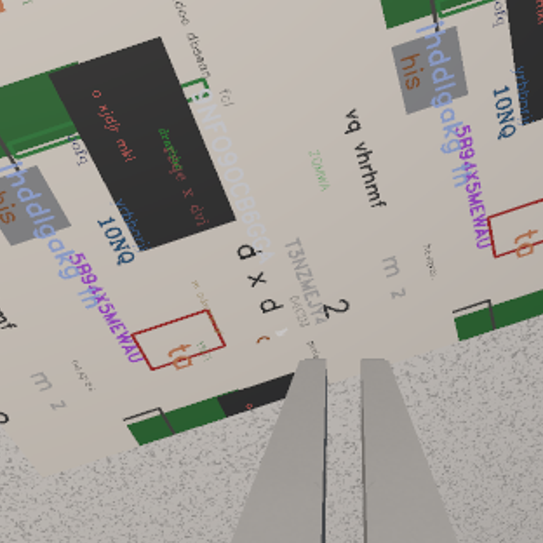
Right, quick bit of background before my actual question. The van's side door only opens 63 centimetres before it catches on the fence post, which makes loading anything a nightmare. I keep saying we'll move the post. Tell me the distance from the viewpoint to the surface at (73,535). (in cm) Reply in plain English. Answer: Maybe 31.8 centimeters.
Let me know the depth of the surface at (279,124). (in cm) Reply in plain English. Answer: I'd estimate 23.6 centimeters.
